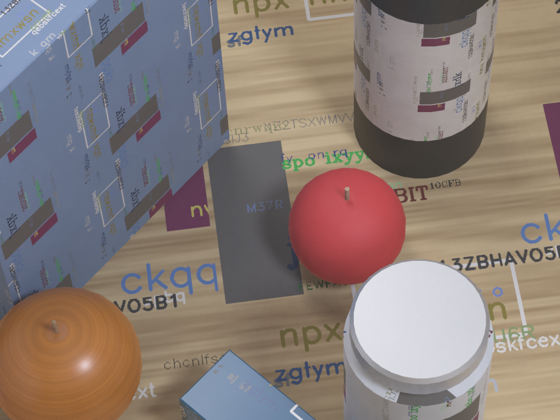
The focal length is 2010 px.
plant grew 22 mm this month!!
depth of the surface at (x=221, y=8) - 1205 mm
